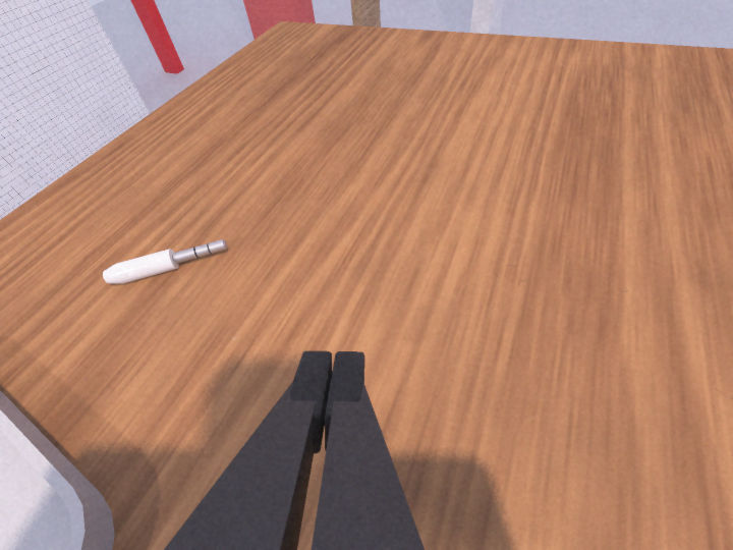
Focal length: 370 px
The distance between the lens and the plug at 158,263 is 207 mm.
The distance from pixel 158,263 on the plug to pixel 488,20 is 2355 mm.
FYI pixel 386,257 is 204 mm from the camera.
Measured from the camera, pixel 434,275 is 193 mm away.
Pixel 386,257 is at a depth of 204 mm.
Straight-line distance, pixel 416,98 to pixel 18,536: 342 mm.
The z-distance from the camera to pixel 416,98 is 311 mm.
